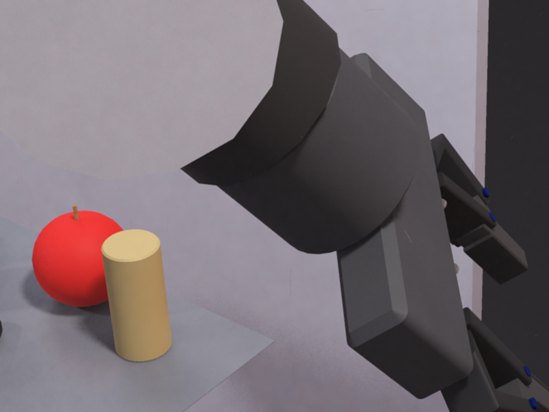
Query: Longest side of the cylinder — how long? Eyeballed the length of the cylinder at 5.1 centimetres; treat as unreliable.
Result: roughly 7.8 centimetres
